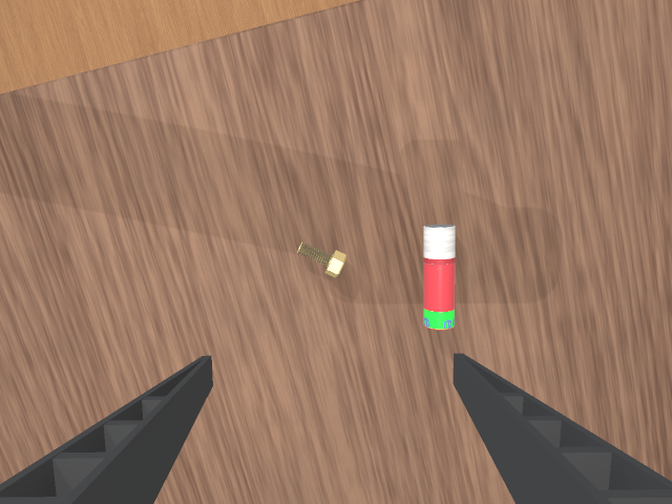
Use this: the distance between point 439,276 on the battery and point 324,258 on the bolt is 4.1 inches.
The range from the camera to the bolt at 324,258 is 15.5 inches.
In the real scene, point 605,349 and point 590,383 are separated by 1.5 inches, point to point.
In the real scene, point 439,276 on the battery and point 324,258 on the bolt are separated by 4.1 inches, point to point.
